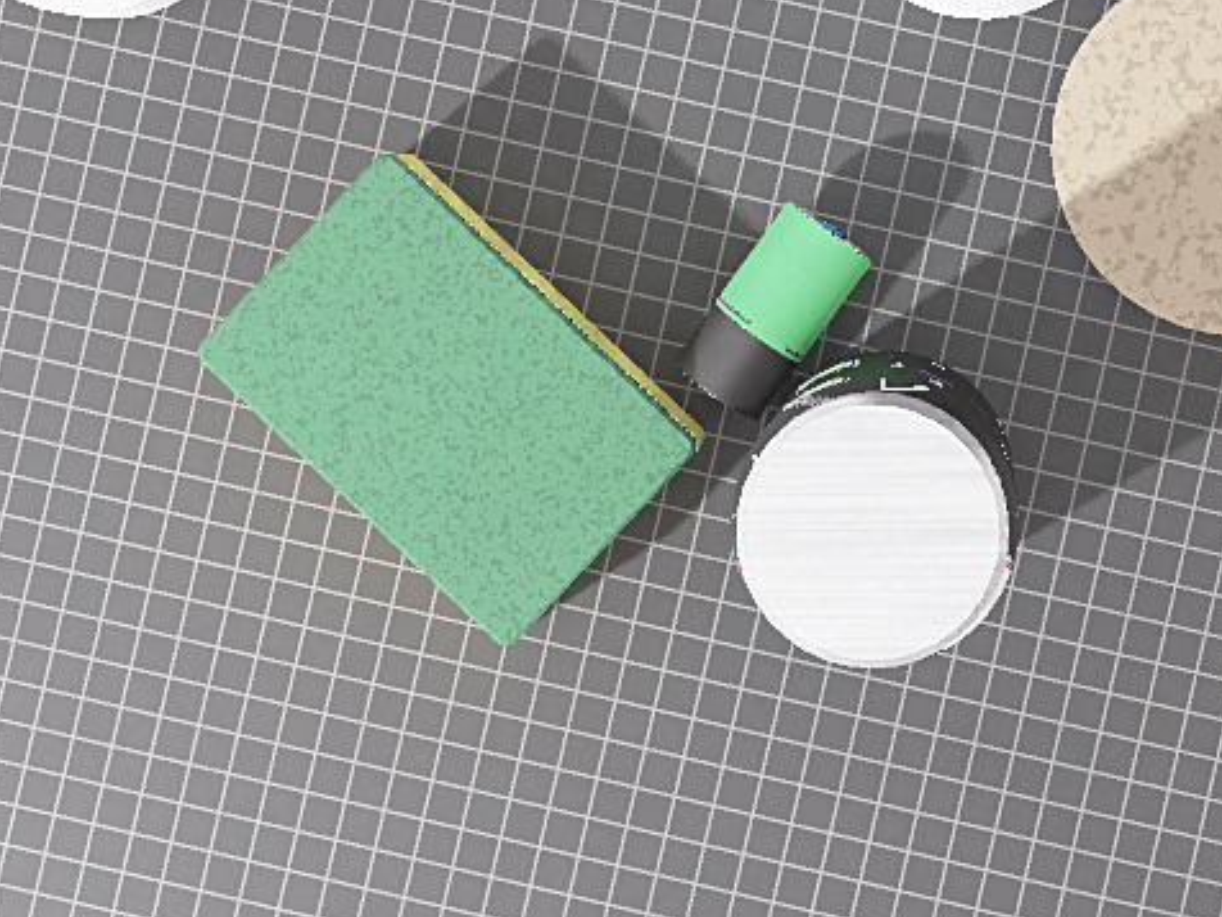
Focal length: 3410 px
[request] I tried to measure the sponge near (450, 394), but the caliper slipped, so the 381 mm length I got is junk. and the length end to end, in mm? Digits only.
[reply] 106
